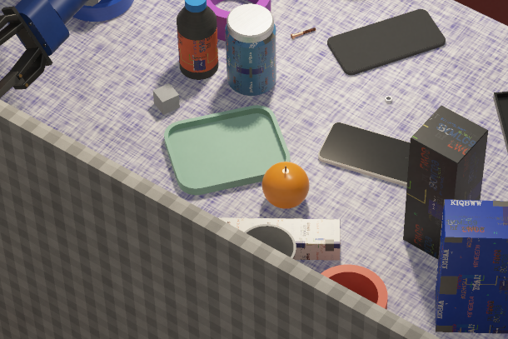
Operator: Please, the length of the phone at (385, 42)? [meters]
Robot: 0.16 m.
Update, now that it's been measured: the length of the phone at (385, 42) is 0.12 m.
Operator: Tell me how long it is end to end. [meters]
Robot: 0.12 m.
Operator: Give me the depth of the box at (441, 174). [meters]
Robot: 1.86 m.
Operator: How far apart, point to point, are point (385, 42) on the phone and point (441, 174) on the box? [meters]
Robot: 0.32 m.
